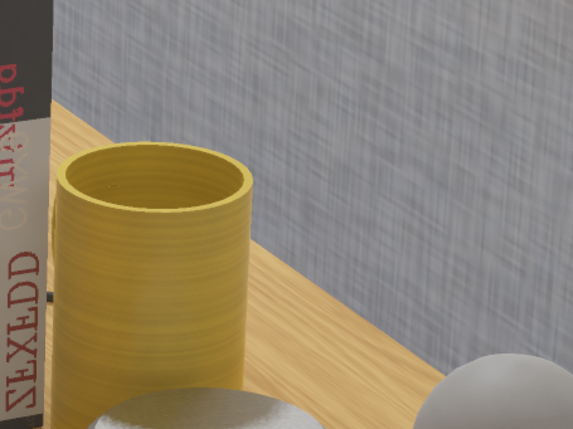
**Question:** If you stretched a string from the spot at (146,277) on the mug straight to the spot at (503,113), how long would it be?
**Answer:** ~0.492 meters

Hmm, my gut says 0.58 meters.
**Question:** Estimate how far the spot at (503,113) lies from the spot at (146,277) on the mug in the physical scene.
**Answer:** ~0.492 meters

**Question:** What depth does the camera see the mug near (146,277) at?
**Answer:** ~1.192 meters

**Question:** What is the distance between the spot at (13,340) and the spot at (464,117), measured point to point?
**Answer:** ~0.502 meters

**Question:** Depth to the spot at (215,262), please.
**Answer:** ~1.199 meters

